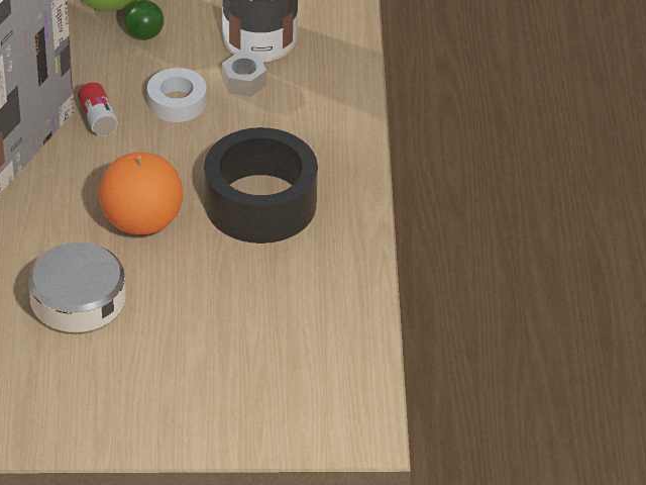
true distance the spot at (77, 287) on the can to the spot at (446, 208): 3.7 feet
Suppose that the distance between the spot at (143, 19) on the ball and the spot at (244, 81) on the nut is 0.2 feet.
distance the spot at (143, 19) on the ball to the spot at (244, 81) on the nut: 0.2 feet
